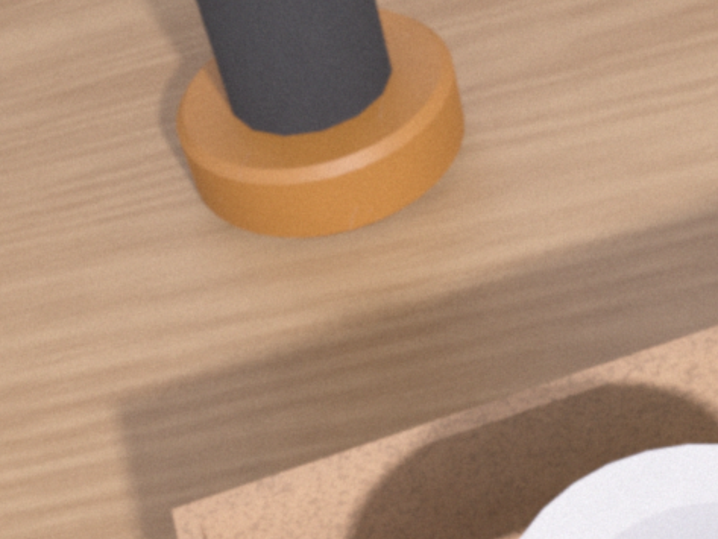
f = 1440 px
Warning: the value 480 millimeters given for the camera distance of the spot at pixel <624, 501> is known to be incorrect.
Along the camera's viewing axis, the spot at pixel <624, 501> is 303 millimeters out.
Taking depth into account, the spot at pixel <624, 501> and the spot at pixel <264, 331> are 239 millimeters apart.
